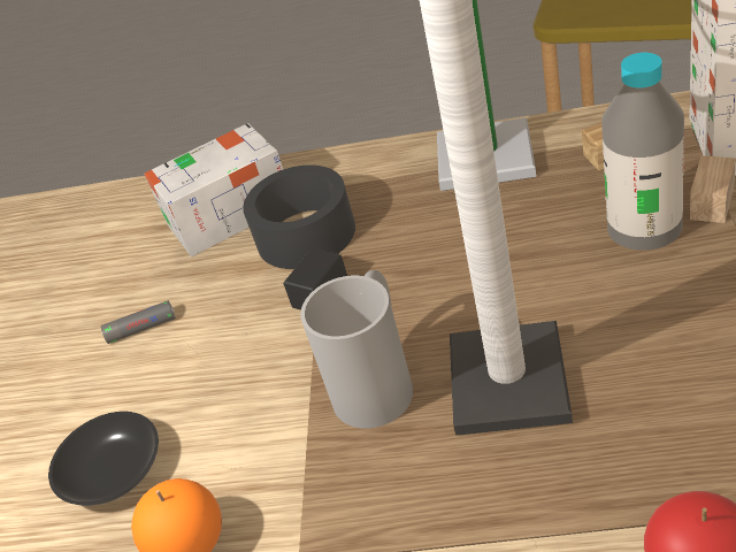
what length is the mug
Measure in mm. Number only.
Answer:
118
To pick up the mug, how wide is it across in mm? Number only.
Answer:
64
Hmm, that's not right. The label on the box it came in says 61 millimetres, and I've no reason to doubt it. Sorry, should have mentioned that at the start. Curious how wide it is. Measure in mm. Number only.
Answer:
61
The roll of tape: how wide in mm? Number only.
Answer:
91
